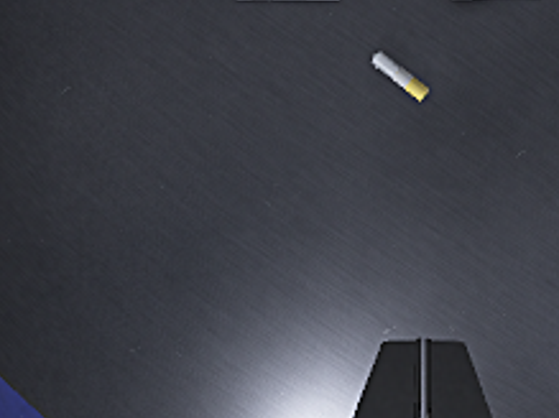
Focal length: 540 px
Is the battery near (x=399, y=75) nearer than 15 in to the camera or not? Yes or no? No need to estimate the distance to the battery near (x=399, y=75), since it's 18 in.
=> no
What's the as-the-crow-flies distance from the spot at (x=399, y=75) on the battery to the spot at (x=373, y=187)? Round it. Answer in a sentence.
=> A straight line from the spot at (x=399, y=75) on the battery to the spot at (x=373, y=187) would be 4 in long.
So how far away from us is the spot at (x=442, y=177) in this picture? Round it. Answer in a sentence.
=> The camera is separated from the spot at (x=442, y=177) by 19 in.
